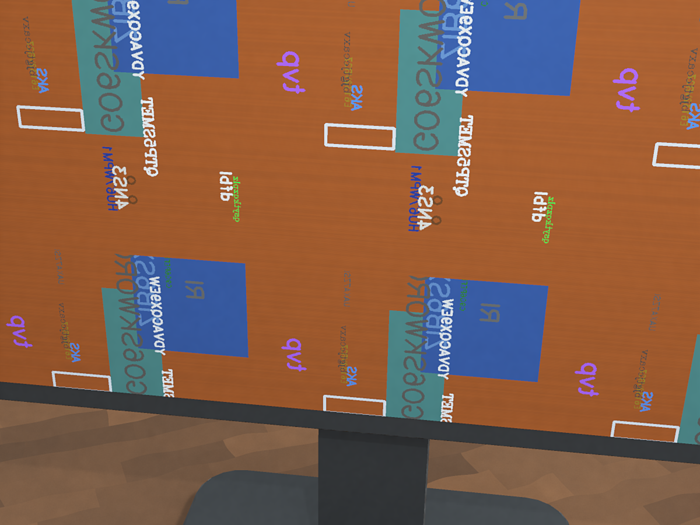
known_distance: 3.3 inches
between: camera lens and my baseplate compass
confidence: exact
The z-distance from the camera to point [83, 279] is 19 inches.
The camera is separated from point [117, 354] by 19.7 inches.
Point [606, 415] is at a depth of 18.8 inches.
